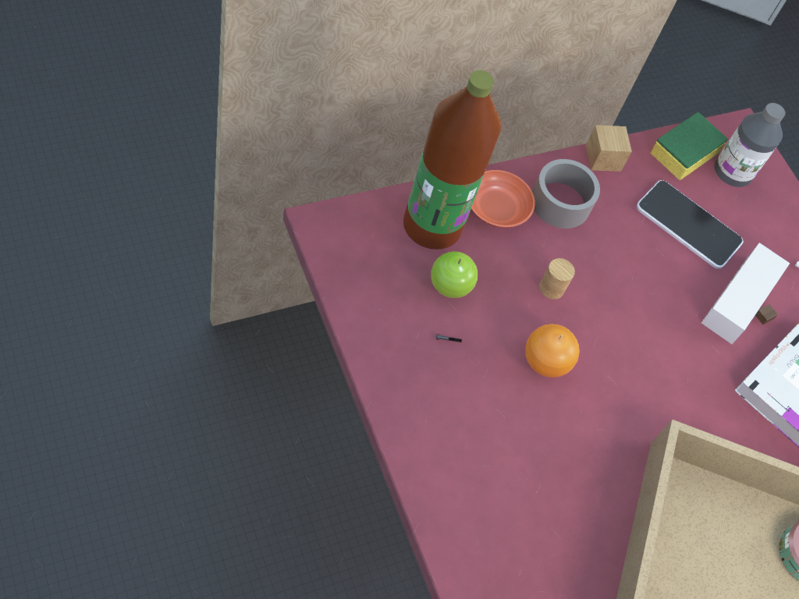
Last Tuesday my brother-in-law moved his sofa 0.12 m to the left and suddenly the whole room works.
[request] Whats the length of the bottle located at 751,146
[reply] 0.15 m
